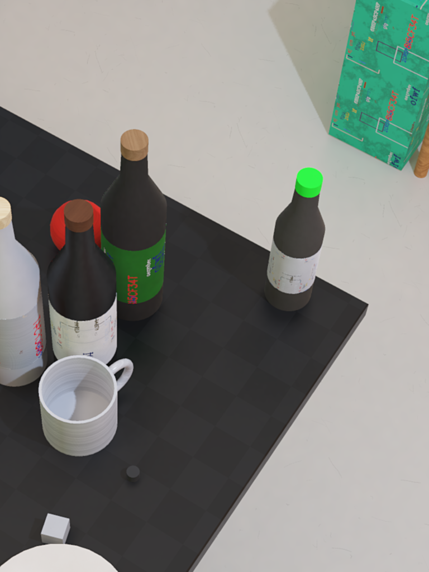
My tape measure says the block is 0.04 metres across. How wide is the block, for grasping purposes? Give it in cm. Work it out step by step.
Actual size ≈ 4.0 cm (your figure)
No estimate is needed, so the answer is 4.0 cm.
